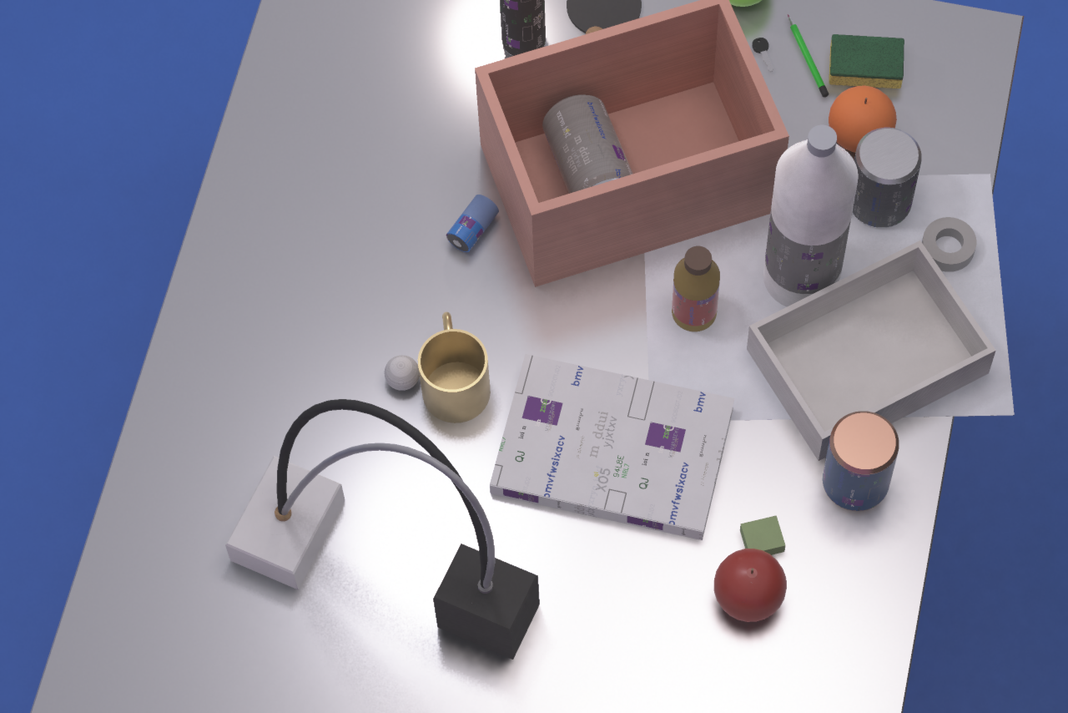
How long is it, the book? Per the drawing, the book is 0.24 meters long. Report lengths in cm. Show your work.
Actual size = 24.0 cm (your figure)
Answer: 24.0 cm
